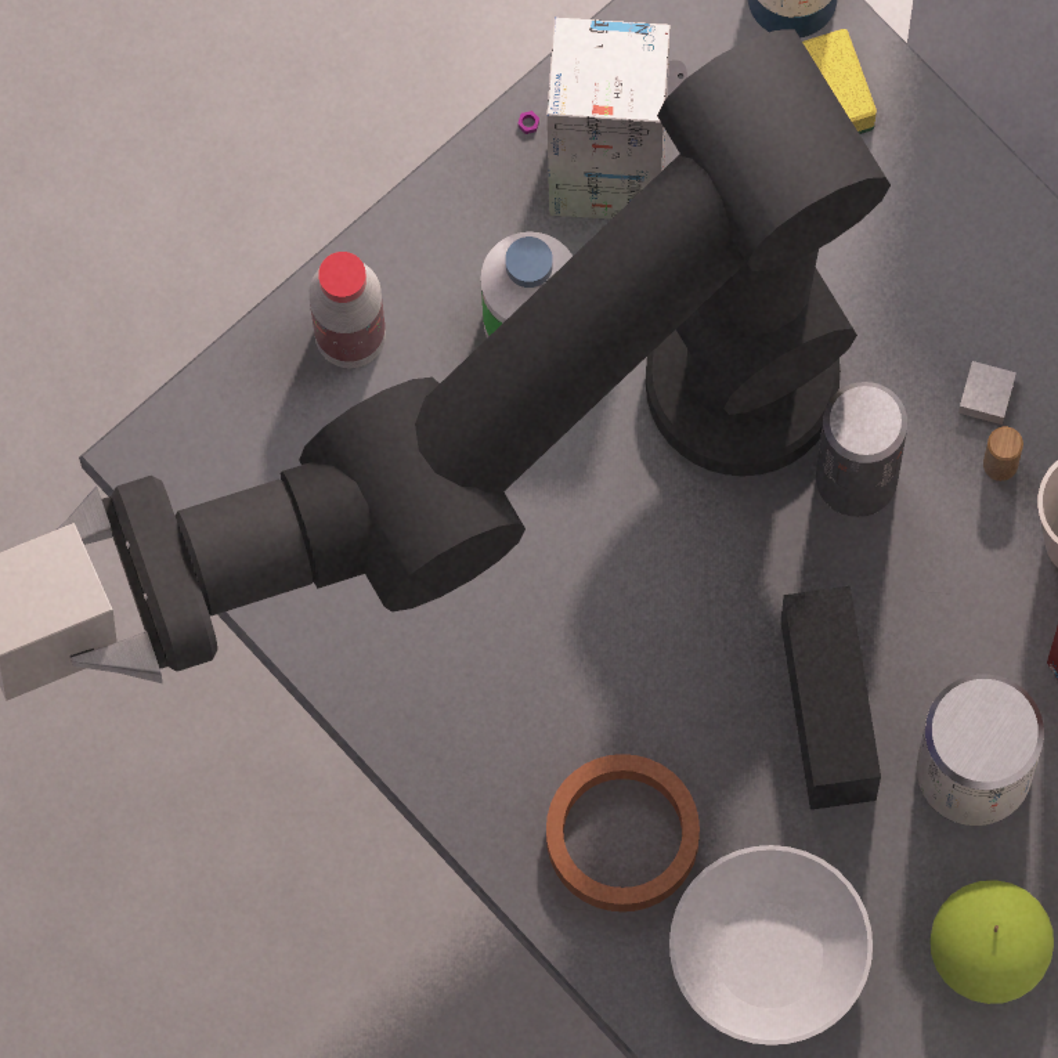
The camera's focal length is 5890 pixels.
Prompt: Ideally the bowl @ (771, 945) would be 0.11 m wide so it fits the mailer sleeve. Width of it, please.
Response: About 0.13 m.

